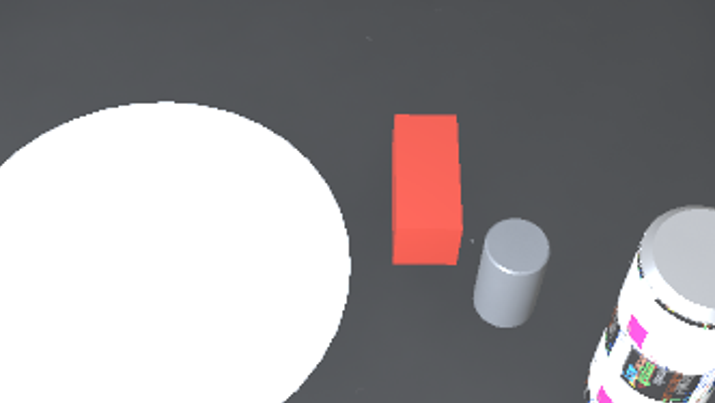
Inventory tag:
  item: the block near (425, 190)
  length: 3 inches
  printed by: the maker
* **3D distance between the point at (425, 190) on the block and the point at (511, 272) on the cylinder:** 3 inches
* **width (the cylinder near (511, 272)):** 1 inch
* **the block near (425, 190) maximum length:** 3 inches
